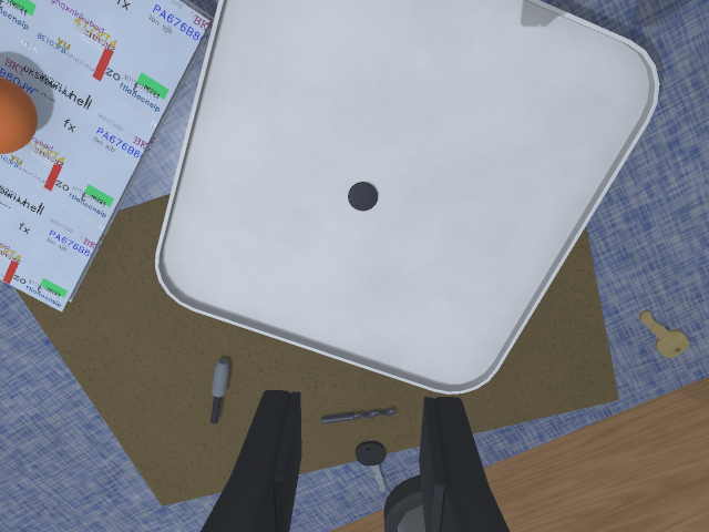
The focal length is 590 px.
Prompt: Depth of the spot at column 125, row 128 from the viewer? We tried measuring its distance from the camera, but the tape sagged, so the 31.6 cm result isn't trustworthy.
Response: Maybe 35.2 cm.

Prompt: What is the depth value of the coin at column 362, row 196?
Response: It's roughly 37.6 cm from the lens.

